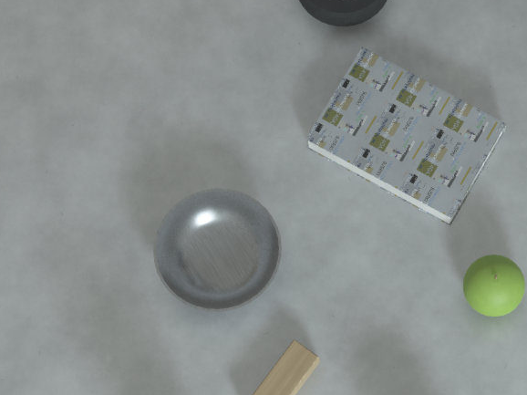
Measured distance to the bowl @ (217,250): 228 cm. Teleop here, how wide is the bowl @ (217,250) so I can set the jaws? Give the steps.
Distance from the camera = 228.0 cm (from the question)
Opposite edges: (160, 278), (273, 221)
Size in pixels = √((273 - 160)² + (278 - 221)²) = 127 px
Focal length ≈ 2100 px
True size = distance from the camera · size in pixels / focal length = 228.0 · 127 / 2100 = 13.8 cm
